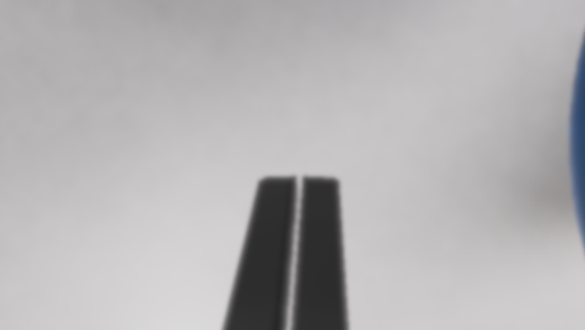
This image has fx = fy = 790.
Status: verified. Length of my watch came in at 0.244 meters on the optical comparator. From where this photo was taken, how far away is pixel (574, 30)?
I'd estimate 0.145 meters.
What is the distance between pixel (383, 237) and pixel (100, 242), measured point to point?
The distance is about 0.069 meters.
